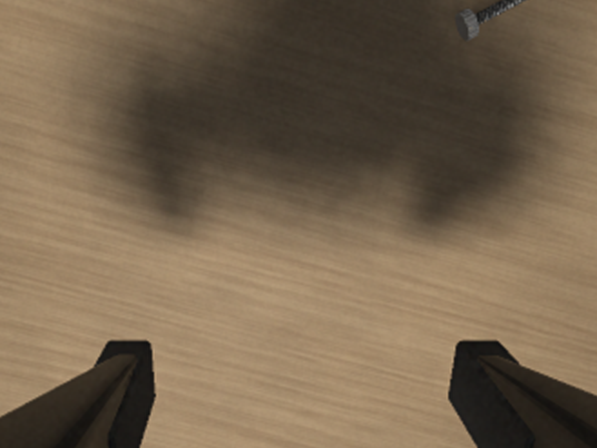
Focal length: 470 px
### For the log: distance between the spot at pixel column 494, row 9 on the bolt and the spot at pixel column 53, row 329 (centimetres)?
16 cm

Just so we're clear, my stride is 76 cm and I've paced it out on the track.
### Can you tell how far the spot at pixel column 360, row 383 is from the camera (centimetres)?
16 cm

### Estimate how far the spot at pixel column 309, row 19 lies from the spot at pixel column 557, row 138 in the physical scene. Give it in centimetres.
8 cm

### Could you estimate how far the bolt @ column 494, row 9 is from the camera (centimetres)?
12 cm

